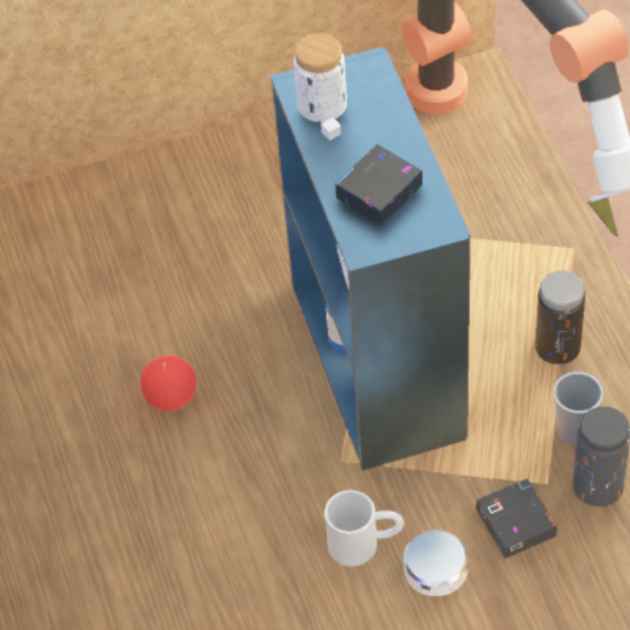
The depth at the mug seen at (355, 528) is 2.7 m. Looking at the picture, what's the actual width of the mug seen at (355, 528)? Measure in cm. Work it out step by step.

Distance = 270.0 cm, as given
Endpoints: (328, 548), (373, 506)
Size in the image = √((373 − 328)² + (548 − 506)²) = 62 px
Focal length ≈ 2030 px
Actual size = distance × size in the image ÷ focal length = 270.0 × 62 ÷ 2030 = 8.2 cm
